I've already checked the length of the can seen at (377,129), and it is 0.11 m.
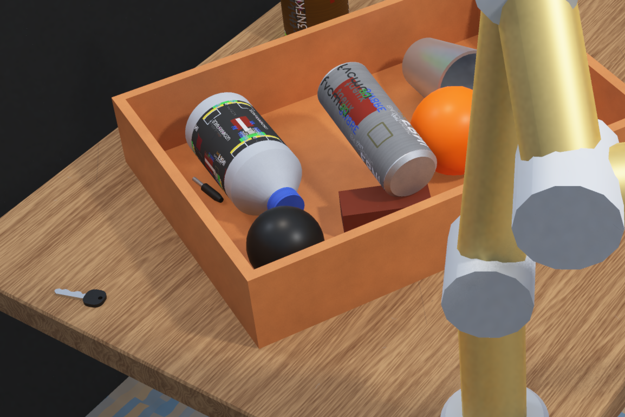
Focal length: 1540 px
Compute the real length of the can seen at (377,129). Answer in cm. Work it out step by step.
True span = 11.0 cm (as stated)
No estimate is needed, so the answer is 11.0 cm.
